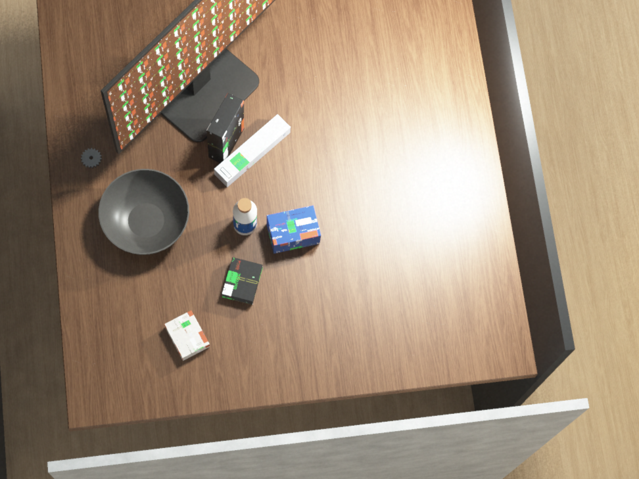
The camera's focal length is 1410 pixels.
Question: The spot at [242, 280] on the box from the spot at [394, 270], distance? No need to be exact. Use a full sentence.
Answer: A straight line from the spot at [242, 280] on the box to the spot at [394, 270] would be 0.3 m long.

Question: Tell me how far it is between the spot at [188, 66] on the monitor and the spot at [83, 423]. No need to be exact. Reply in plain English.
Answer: Straight-line distance, the spot at [188, 66] on the monitor to the spot at [83, 423]: 0.8 m.

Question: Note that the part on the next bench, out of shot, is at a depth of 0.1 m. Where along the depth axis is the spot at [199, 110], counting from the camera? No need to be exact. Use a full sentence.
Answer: The spot at [199, 110] has a depth from the camera of 3.2 m.

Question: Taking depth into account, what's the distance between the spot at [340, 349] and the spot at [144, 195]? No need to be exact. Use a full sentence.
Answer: From the spot at [340, 349] to the spot at [144, 195] it is 0.6 m.

